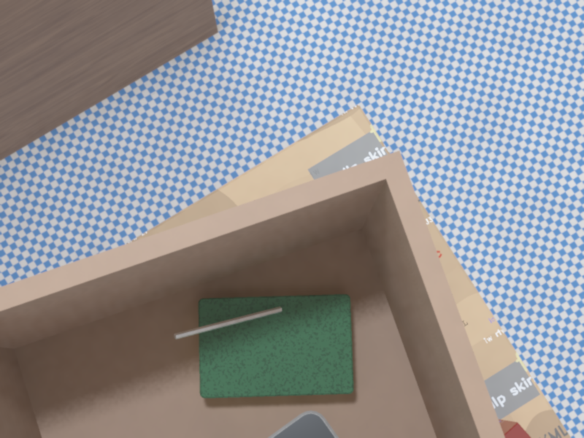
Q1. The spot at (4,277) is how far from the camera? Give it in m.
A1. About 1.544m

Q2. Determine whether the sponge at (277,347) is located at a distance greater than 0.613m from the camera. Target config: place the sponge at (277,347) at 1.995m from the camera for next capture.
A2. Yes

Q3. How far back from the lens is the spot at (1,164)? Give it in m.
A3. About 1.565m

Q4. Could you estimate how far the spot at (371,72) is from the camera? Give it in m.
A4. About 1.585m

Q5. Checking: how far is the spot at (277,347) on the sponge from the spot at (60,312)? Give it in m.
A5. About 0.167m

